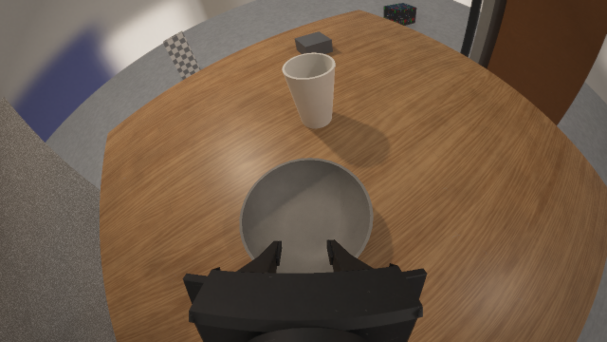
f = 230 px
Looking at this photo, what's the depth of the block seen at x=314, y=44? about 16.4 inches
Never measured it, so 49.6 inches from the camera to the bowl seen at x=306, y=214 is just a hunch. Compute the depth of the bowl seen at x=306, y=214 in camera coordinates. about 9.8 inches
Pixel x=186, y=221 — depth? about 10.6 inches
